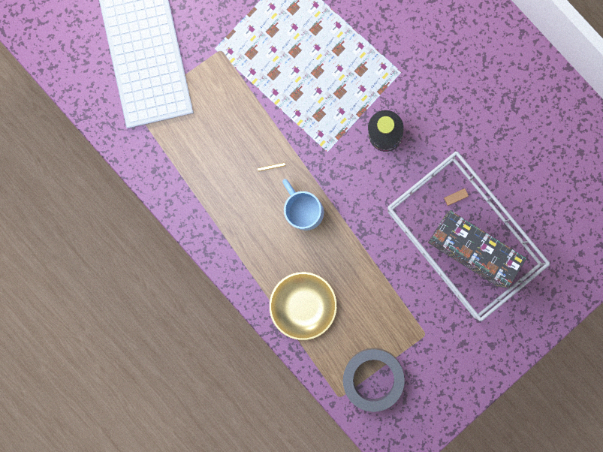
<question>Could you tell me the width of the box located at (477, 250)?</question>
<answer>7 centimeters</answer>
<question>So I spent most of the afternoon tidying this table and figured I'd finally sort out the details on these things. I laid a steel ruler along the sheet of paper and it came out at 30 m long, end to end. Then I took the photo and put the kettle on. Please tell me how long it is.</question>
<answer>It looks closer to 30 centimeters, so I'd double-check that 30 m.</answer>
